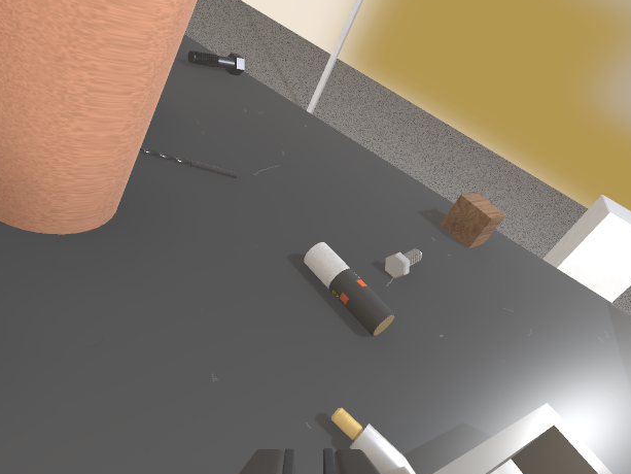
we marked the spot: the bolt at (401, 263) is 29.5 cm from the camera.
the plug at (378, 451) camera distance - 17.5 cm
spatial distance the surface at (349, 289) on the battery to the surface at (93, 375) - 13.1 cm
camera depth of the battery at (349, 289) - 24.7 cm
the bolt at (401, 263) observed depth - 29.5 cm
